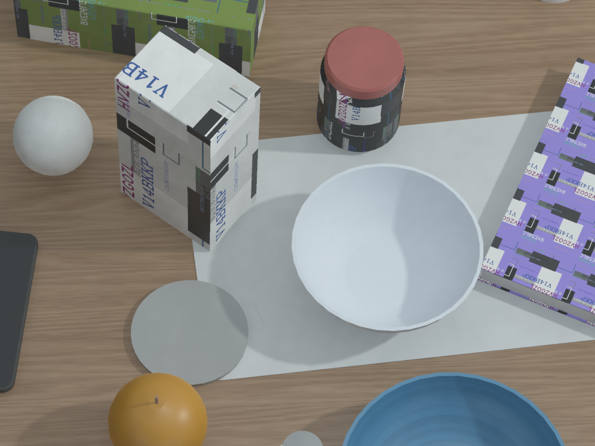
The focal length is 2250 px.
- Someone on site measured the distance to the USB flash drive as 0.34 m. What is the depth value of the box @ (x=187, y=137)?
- Approximately 1.73 m
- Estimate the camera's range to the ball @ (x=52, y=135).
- Approximately 1.84 m
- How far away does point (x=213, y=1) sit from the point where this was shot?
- Approximately 1.91 m
